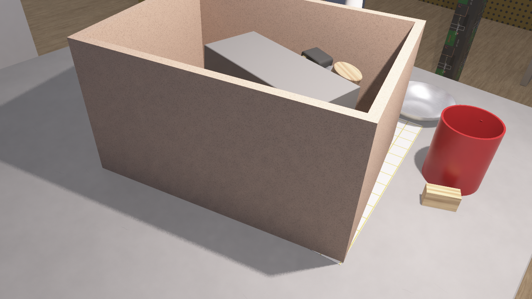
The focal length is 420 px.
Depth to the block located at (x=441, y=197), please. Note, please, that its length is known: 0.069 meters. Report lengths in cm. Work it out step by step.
Actual span = 6.9 cm (from the question)
Edges: (422, 193), (460, 201)
Span in the image = sqrt((460 - 422)**2 + (201 - 193)**2) = 39 px
Distance = focal length * actual span / span in the image = 420 * 6.9 / 39 = 74.3 cm
